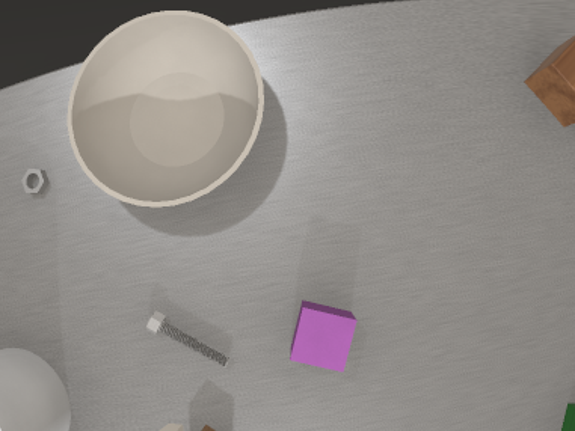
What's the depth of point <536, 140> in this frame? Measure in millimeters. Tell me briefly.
Relative to the camera, point <536, 140> sits at a depth of 312 millimetres.
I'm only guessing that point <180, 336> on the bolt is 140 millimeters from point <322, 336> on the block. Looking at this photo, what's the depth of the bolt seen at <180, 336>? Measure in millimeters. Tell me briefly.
The distance between the lens and the bolt seen at <180, 336> is 303 millimetres.
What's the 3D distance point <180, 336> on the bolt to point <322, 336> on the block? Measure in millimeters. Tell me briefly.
Between point <180, 336> on the bolt and point <322, 336> on the block, the distance is 91 millimetres.
